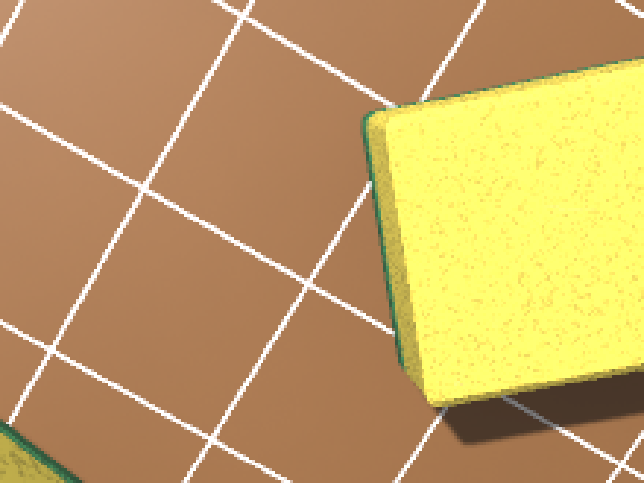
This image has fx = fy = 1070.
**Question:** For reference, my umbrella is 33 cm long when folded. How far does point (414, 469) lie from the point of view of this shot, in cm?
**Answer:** 25

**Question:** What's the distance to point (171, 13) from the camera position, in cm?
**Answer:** 23

